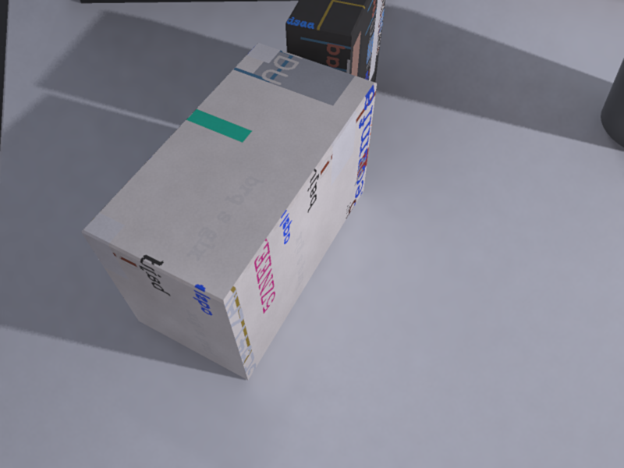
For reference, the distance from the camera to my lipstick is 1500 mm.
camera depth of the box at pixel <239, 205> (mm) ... 193
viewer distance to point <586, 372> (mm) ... 235
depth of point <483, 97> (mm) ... 335
